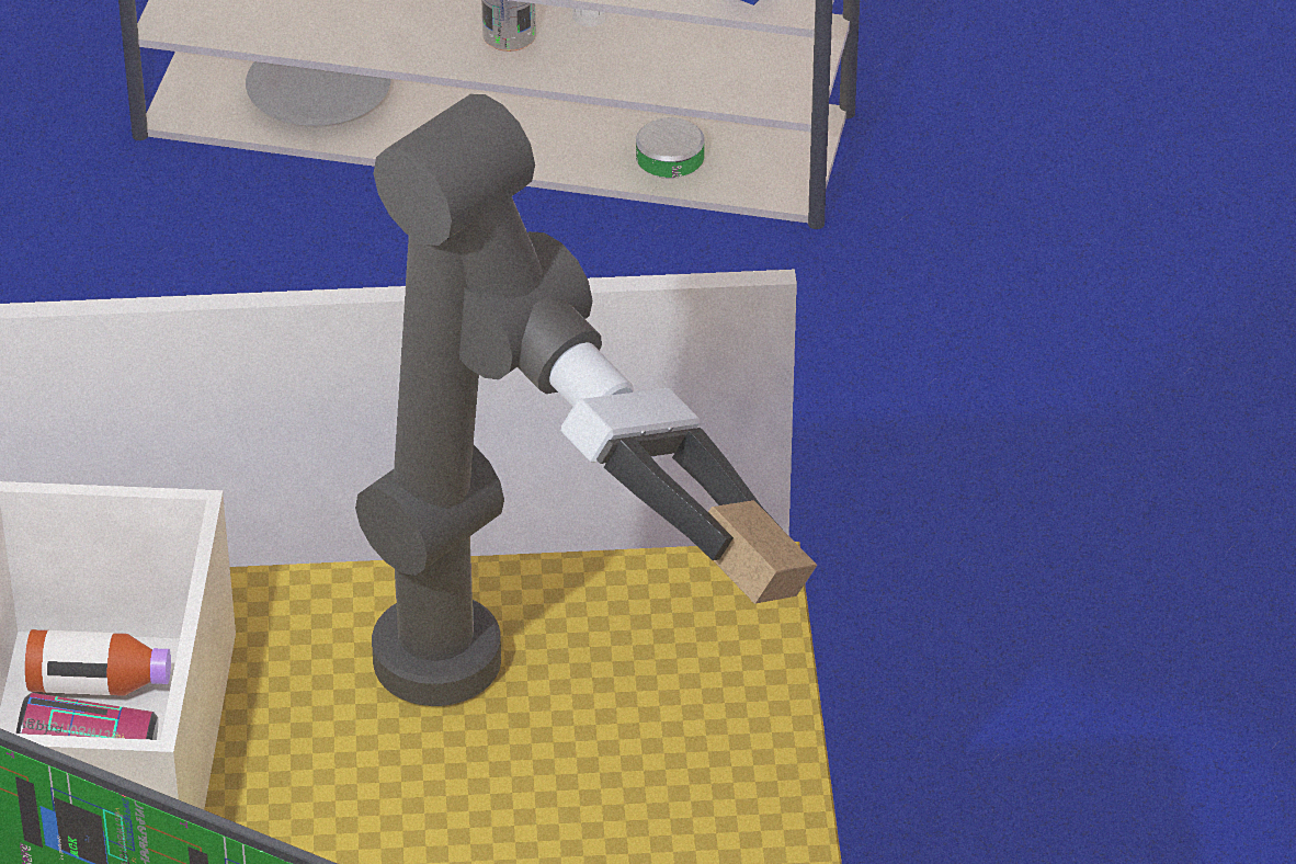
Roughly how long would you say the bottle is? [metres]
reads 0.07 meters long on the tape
0.07 meters.
